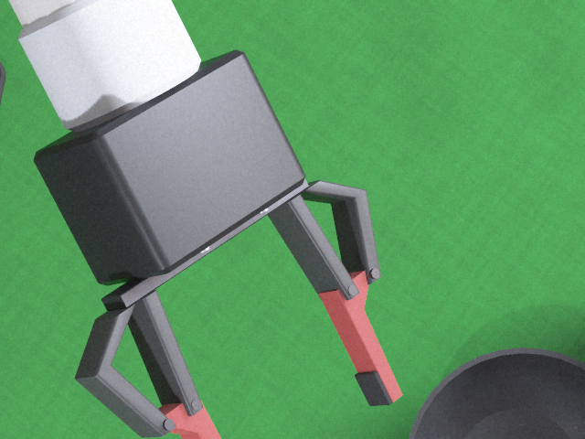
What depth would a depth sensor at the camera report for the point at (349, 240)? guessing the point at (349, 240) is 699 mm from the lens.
760 mm

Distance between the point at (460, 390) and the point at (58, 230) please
238 mm

